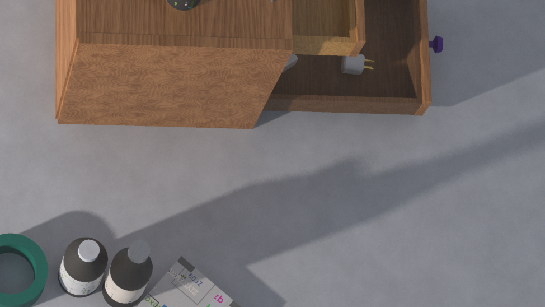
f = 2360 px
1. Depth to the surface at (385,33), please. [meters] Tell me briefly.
Relative to the camera, the surface at (385,33) sits at a depth of 3.73m.
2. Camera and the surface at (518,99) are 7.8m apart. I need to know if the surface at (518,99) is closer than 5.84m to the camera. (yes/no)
no
